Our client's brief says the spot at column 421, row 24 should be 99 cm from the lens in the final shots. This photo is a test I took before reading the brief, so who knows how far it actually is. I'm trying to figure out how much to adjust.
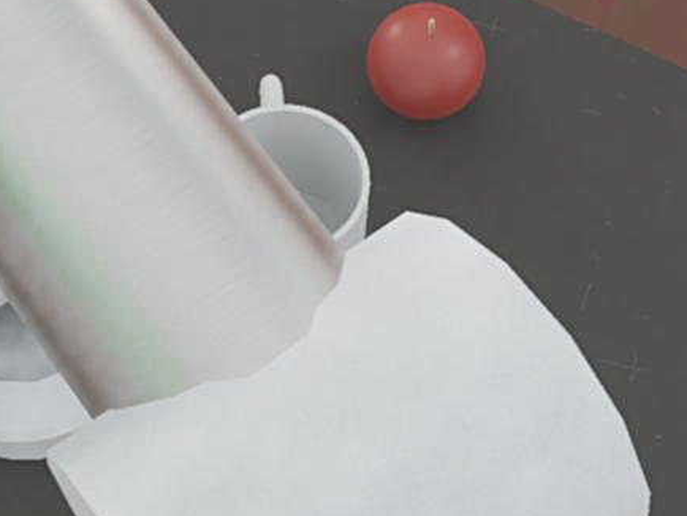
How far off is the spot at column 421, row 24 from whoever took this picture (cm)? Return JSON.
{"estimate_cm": 81.8}

